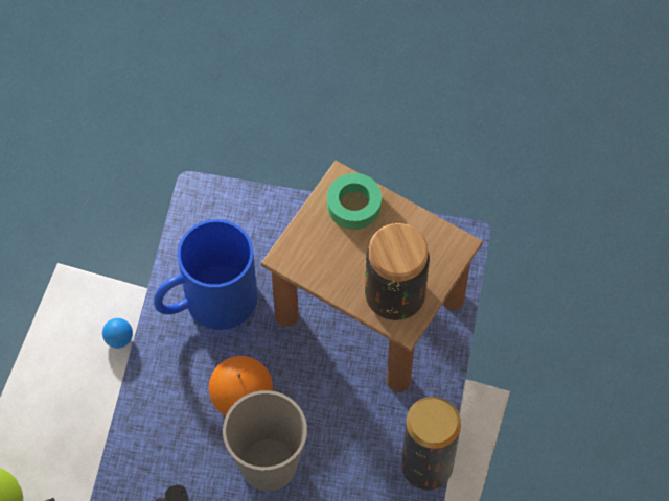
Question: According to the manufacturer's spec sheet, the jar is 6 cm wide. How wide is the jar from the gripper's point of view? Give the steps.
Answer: True size = 6.0 cm (your figure)
No estimate is needed, so the answer is 6.0 cm.
